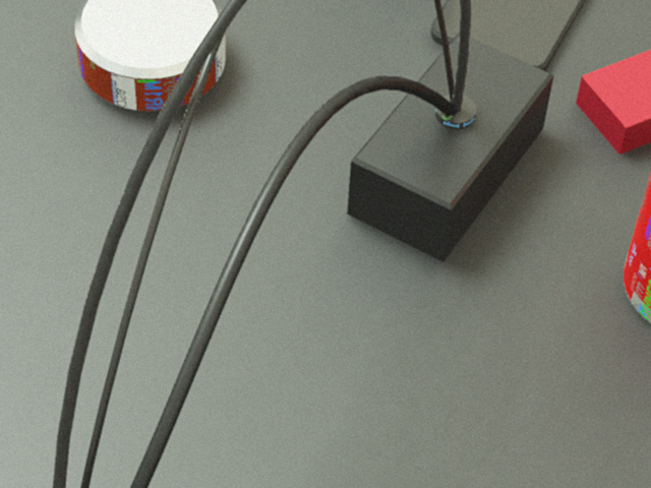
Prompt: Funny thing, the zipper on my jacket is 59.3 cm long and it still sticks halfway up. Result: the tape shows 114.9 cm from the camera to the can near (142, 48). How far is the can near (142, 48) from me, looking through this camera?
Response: 114.9 cm

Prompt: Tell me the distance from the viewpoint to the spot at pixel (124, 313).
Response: Roughly 77.2 cm

